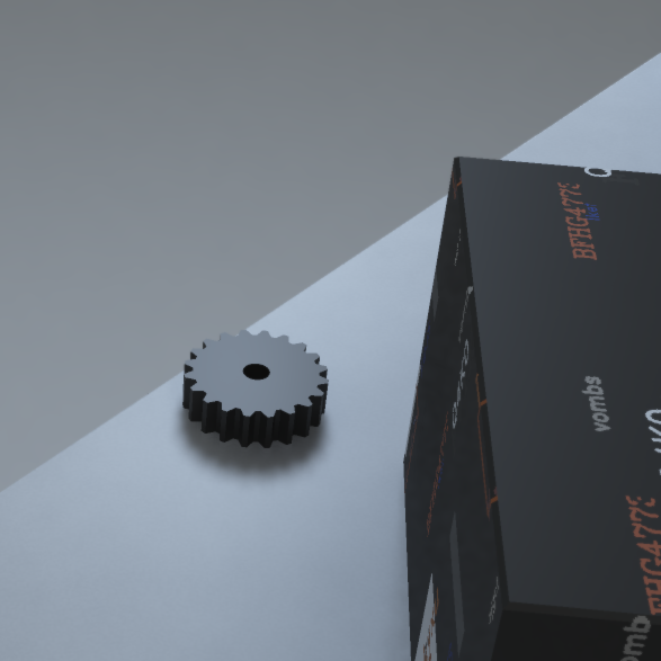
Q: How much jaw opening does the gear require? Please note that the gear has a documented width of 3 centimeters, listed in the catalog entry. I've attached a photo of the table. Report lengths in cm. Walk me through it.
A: Actual span ≈ 3.0 cm, as given
No estimate is needed, so the answer is 3.0 cm.
